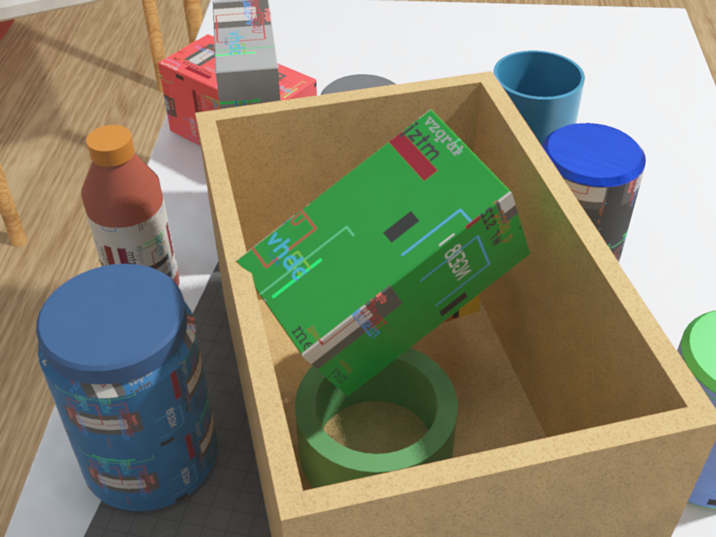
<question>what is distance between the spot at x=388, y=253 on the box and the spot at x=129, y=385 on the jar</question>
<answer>15.6 centimeters.</answer>
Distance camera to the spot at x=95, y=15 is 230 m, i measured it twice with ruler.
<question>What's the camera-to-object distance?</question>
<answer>I think there's been a mix-up: it looks like 225.6 centimeters, not 230 m.</answer>
